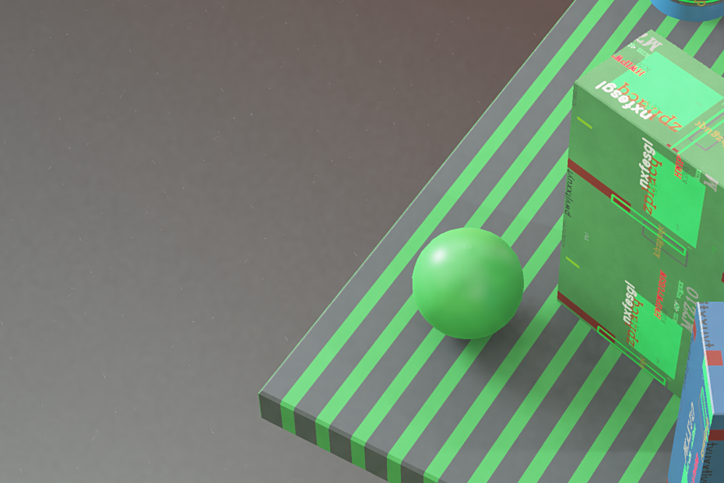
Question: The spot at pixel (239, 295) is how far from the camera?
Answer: 2382 millimeters

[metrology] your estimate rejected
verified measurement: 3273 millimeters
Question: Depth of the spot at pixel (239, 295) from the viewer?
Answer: 3273 millimeters

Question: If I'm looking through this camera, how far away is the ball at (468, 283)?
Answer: 1533 millimeters

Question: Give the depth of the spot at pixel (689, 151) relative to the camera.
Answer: 1369 millimeters

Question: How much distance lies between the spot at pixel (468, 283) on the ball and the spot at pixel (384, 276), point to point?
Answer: 137 millimeters

